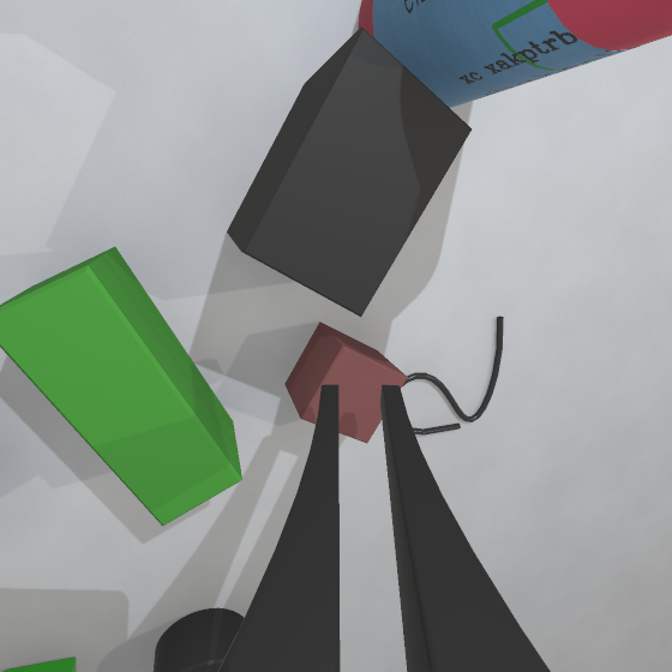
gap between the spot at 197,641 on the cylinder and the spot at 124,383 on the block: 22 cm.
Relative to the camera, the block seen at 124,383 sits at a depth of 18 cm.
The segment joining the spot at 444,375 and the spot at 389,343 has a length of 6 cm.
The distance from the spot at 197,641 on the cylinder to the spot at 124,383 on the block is 22 cm.
